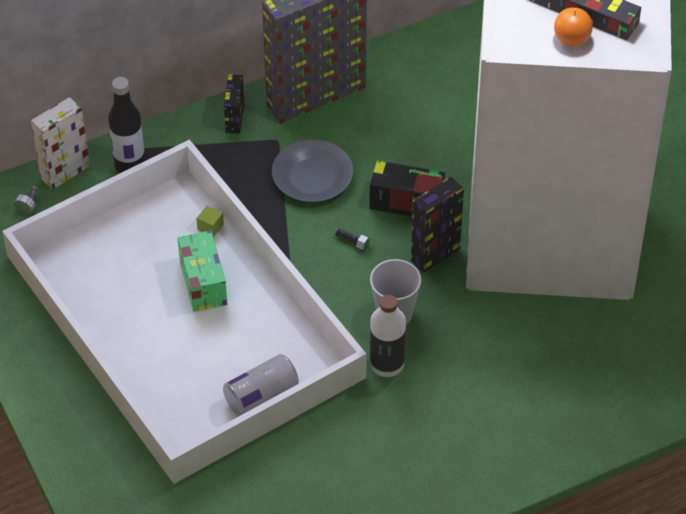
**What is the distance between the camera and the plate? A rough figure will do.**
about 14 feet

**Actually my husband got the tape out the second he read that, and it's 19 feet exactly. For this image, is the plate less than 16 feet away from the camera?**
no

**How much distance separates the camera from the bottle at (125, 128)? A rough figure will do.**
about 18 feet

